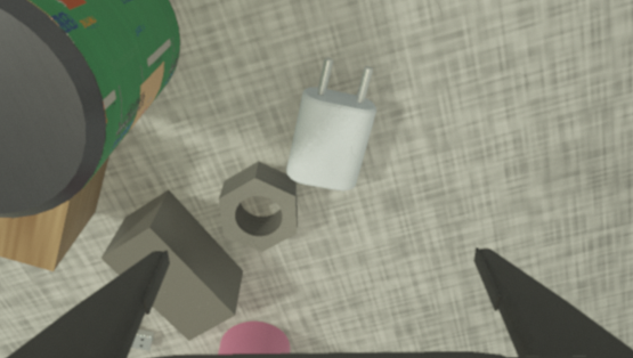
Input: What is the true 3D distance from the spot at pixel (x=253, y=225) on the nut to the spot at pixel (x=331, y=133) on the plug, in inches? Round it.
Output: 3 inches
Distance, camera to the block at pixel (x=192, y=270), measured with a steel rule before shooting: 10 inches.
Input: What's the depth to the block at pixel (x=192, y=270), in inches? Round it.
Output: 10 inches
